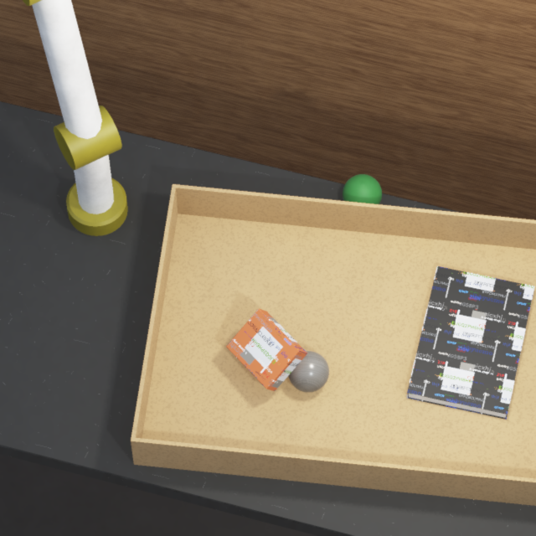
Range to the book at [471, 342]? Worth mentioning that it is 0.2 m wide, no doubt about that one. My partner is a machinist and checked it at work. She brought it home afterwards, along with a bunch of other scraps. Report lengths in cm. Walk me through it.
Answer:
Physical size ≈ 20.0 cm (from the question)
Endpoints: (421, 331), (520, 352)
Size in the image = √((520 - 421)² + (352 - 331)²) = 101 px
Focal length ≈ 2300 px
Depth = focal length · physical size / size in the image = 2300 · 20.0 / 101 = 455.4 cm
